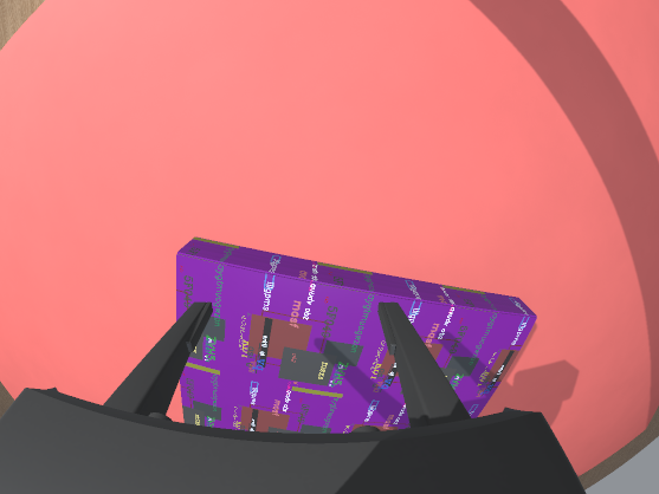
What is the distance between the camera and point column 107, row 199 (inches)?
7
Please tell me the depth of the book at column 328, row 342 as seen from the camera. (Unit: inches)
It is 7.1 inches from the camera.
7.1
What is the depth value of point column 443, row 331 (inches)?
7.1
